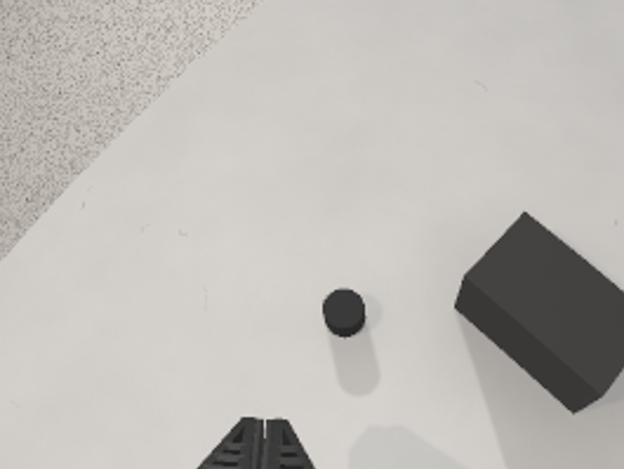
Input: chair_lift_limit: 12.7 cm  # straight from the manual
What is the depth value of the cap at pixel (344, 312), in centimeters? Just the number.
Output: 20.8
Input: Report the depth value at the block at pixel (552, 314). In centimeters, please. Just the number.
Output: 17.8
